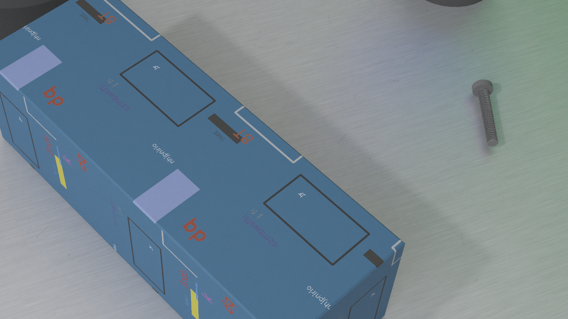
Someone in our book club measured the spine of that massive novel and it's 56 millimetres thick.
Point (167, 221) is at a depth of 429 millimetres.
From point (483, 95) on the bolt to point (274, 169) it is 162 millimetres.
